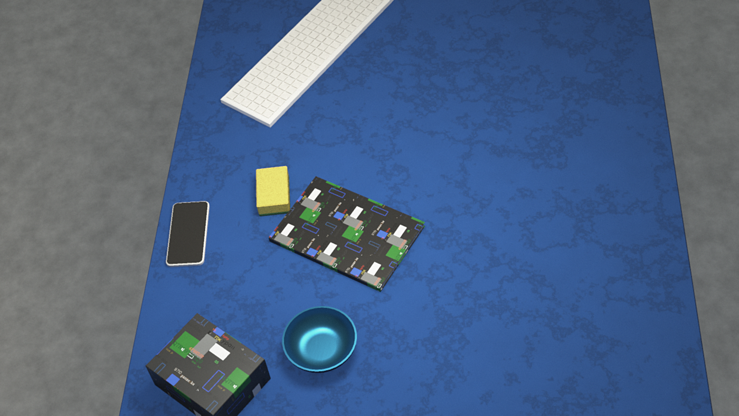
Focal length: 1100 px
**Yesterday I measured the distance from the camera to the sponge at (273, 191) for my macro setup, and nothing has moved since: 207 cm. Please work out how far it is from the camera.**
207 cm.

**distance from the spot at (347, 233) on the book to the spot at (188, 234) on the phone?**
30 cm.

